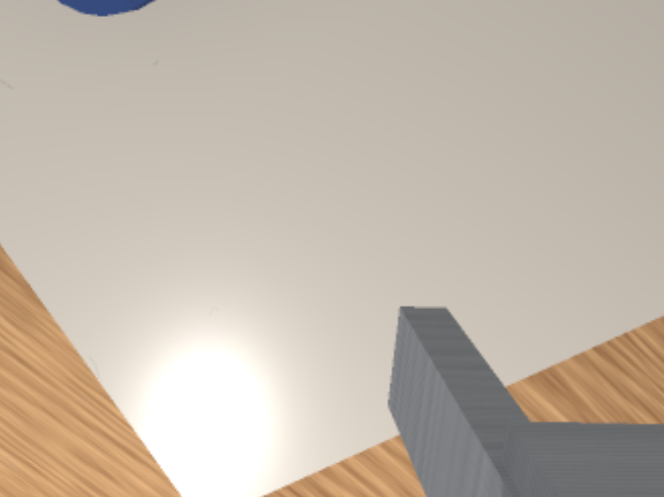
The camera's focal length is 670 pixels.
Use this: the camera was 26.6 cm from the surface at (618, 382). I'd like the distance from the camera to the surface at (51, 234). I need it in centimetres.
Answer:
21.9 cm
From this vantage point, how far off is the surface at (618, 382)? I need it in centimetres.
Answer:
26.6 cm
